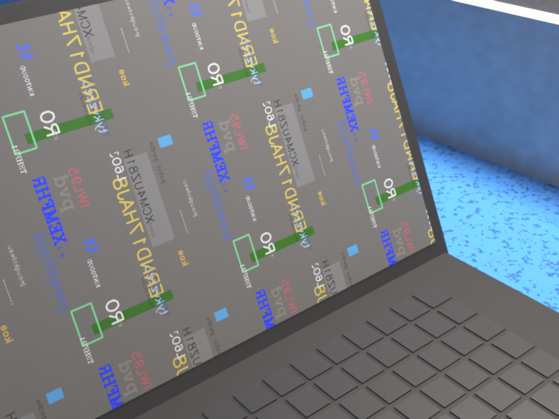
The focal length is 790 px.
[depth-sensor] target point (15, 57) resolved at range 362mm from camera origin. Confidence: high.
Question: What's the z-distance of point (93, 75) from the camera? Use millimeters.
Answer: The distance between the lens and point (93, 75) is 384mm.

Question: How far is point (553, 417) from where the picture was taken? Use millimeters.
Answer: The depth at point (553, 417) is 389mm.

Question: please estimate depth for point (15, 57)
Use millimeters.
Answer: Point (15, 57) has a depth from the camera of 362mm.

